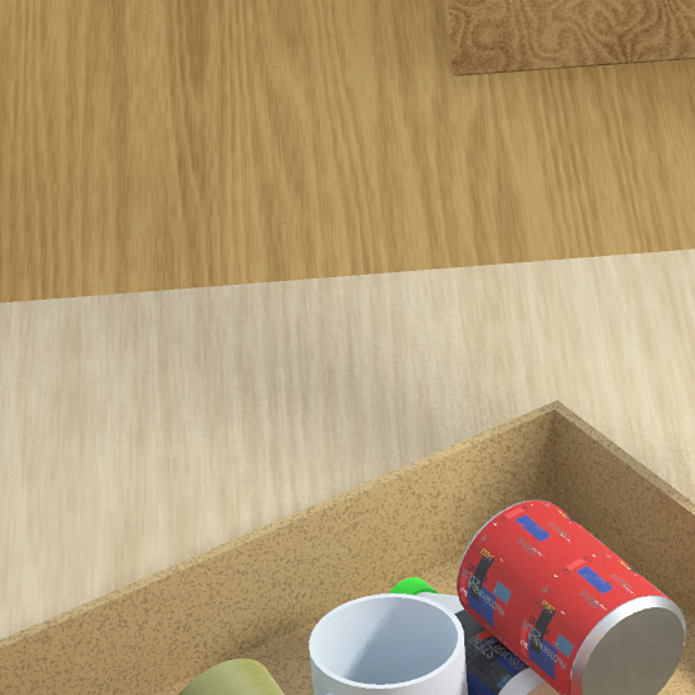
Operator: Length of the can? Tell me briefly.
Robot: 0.13 m end to end.
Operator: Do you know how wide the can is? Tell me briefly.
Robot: Looks like 0.07 m.
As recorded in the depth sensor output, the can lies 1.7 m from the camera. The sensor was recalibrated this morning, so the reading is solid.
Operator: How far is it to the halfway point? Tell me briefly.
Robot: Going by the figure you gave, it's 0.85 m.
